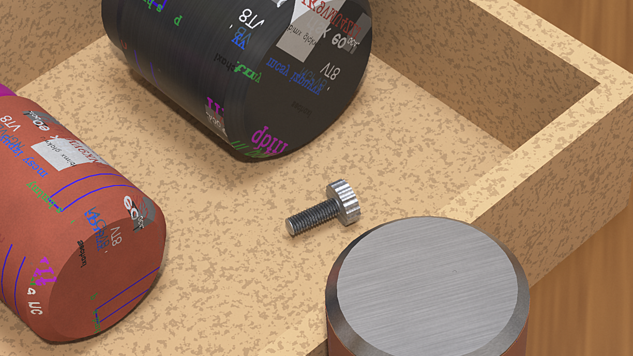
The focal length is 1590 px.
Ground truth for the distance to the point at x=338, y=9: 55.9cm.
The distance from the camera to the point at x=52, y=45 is 62.4cm.
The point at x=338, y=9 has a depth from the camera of 55.9cm.
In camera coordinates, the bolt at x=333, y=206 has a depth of 56.3cm.
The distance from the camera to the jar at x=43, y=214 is 50.6cm.
